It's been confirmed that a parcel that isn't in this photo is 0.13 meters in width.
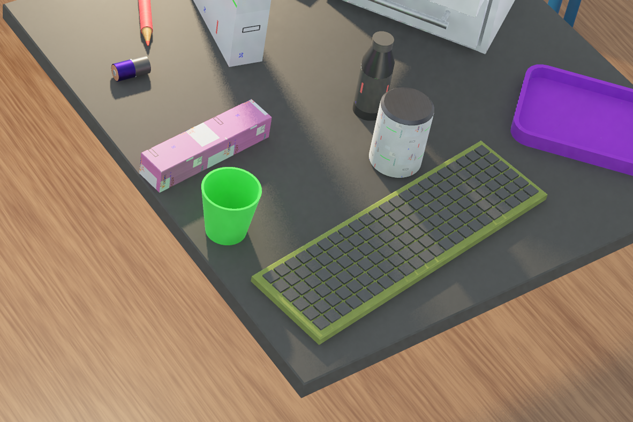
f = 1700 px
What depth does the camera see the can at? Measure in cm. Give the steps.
Physical size ~ 7.3 cm
Endpoints: (374, 126), (426, 139)
Size in the image = sqrt((426 - 374)**2 + (139 - 126)**2) = 54 px
Depth = focal length * physical size / size in the image = 1700 * 7.3 / 54 = 229.8 cm
